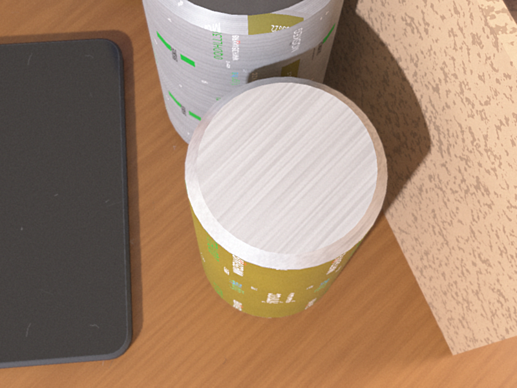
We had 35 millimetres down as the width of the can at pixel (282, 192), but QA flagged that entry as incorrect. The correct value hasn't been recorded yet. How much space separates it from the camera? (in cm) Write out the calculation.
True size: about 6.4 cm
Opposite edges: (193, 134), (356, 248)
Size in the image = sqrt((356 - 193)^2 + (248 - 134)^2) = 199 px
Focal length: about 760 px
Depth = focal length * true size / size in the image = 760 * 6.4 / 199 = 24.4 cm
